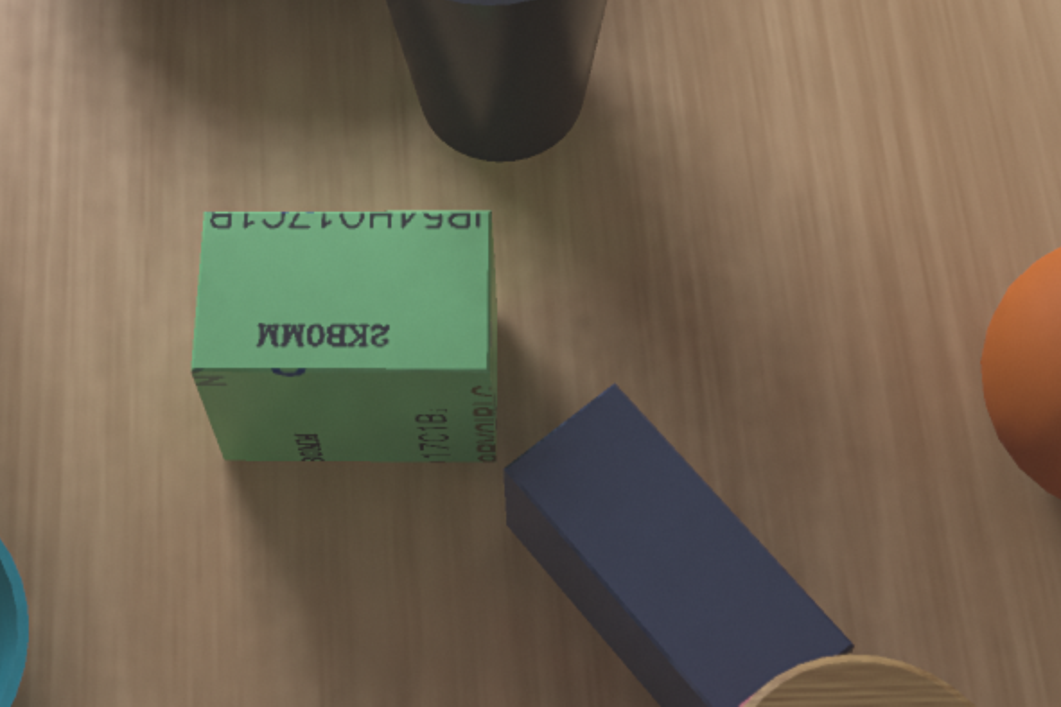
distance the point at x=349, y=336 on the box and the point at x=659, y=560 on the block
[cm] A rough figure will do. The 3D distance between the point at x=349, y=336 on the box and the point at x=659, y=560 on the block comes to 10 cm.
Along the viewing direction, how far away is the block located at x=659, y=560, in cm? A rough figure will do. The scene depth at the block located at x=659, y=560 is 53 cm.
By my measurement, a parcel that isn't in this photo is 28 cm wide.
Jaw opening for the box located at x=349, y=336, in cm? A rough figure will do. Measured across, the box located at x=349, y=336 comes to 8 cm.
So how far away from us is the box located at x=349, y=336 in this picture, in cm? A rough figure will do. The scene depth at the box located at x=349, y=336 is 55 cm.
